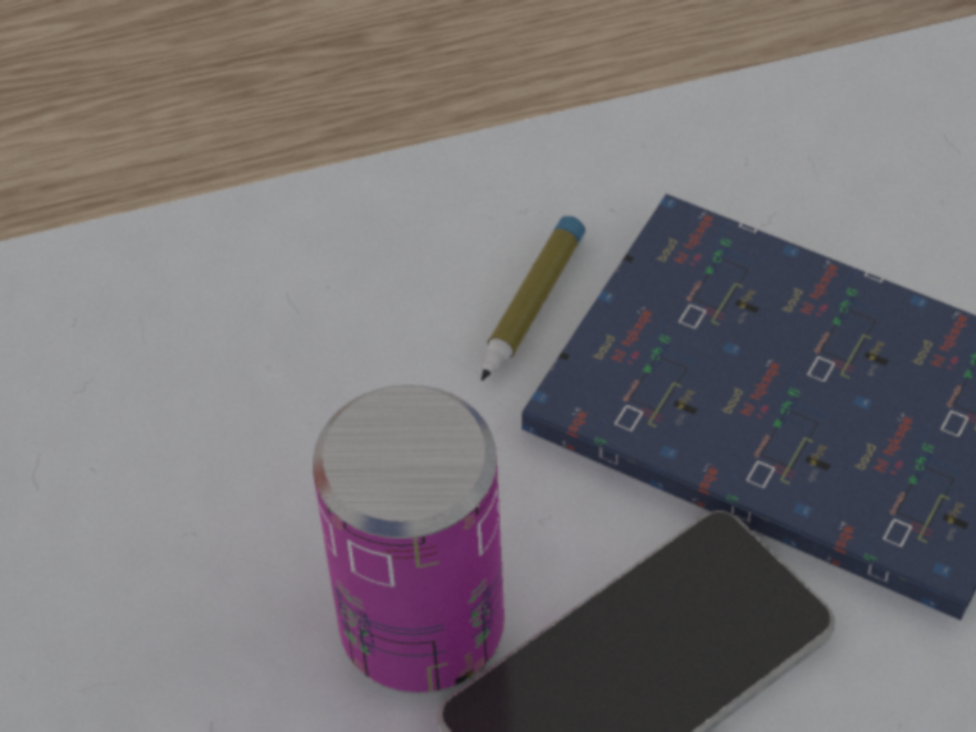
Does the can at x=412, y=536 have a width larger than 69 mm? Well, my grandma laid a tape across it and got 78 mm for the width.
Yep

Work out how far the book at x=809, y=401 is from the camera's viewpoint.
Approx. 1189 mm

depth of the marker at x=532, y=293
Approx. 1234 mm

